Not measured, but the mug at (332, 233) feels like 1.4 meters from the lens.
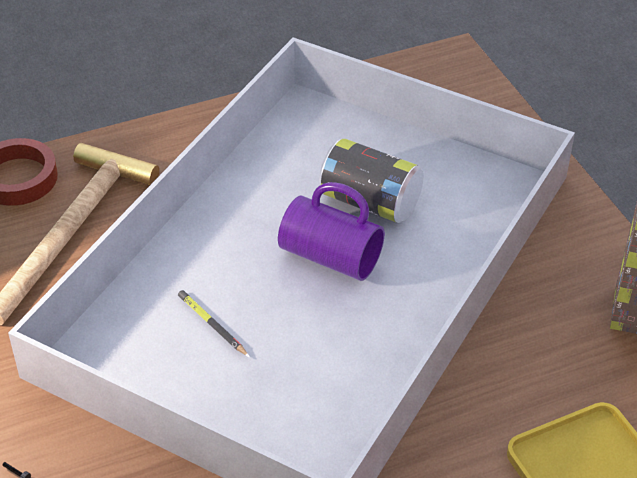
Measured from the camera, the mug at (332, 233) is 1.47 meters away.
